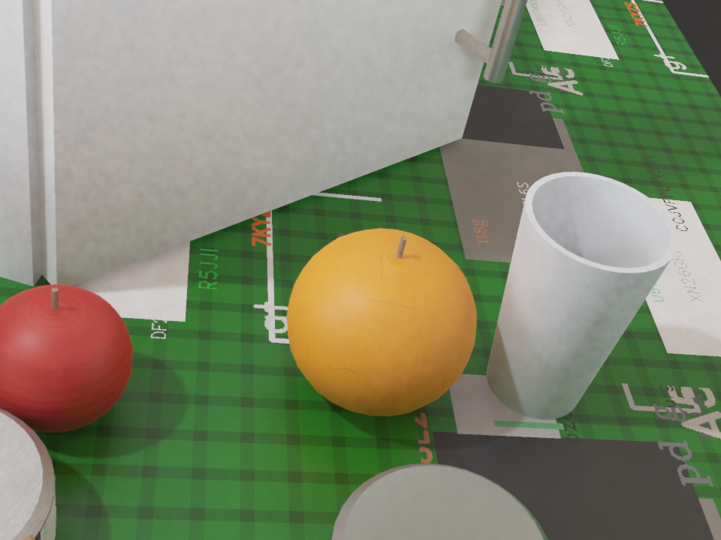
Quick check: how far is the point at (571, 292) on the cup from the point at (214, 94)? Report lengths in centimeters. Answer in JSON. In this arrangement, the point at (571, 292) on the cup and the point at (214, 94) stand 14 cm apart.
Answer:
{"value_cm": 14}
